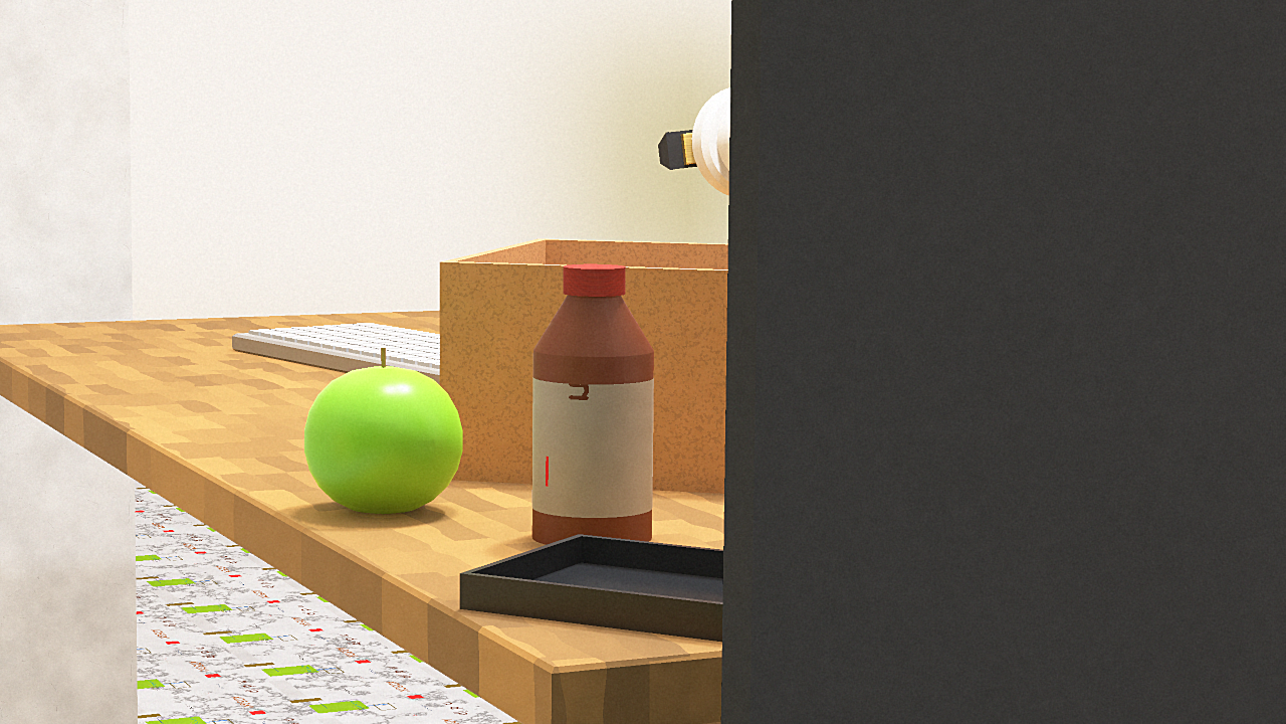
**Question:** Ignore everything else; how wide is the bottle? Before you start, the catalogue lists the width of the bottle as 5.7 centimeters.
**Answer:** 5.7 centimeters

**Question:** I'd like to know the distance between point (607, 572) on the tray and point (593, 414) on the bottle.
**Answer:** 9.3 centimeters

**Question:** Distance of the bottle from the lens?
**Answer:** 118.6 centimeters

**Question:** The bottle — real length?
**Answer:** 12.7 centimeters

